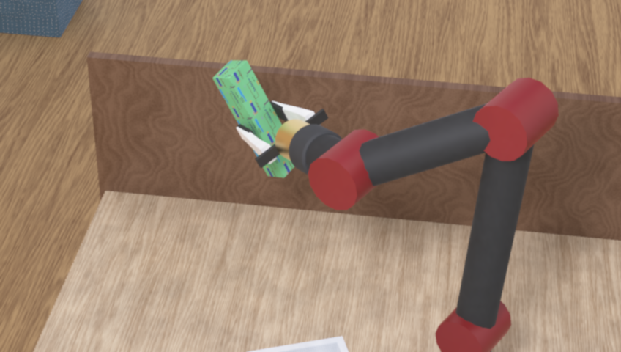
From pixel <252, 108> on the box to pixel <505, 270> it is 0.4 m.
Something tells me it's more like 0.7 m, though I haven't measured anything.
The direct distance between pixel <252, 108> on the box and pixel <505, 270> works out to 0.4 m.
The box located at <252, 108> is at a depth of 1.9 m.
